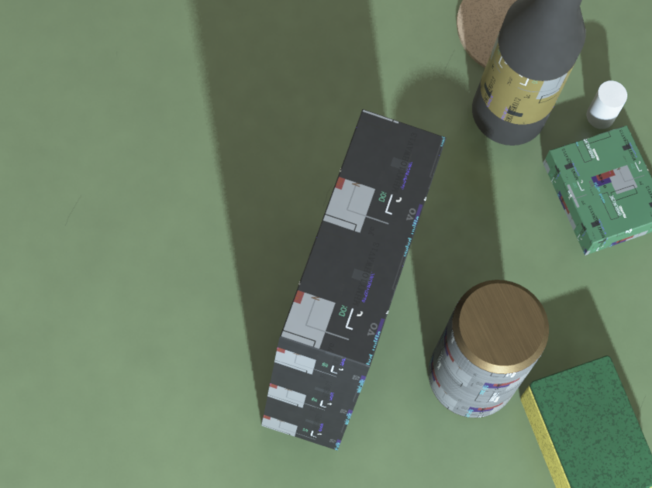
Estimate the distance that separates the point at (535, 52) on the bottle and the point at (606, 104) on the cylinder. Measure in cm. Roughly 13.4 cm in a straight line.
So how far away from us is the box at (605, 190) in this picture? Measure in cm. It's 126.4 cm away.
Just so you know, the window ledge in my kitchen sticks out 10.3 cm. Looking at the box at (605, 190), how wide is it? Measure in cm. Roughly 7.2 cm.
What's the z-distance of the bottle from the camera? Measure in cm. Close to 116.2 cm.
